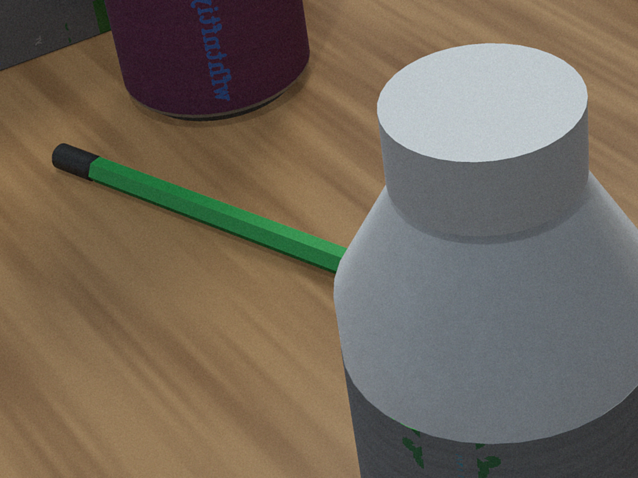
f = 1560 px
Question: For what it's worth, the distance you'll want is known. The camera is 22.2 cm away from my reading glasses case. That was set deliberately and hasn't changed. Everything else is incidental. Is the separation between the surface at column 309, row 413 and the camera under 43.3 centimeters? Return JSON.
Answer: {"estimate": true}

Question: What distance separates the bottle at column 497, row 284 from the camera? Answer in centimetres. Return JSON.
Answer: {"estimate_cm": 22.1}

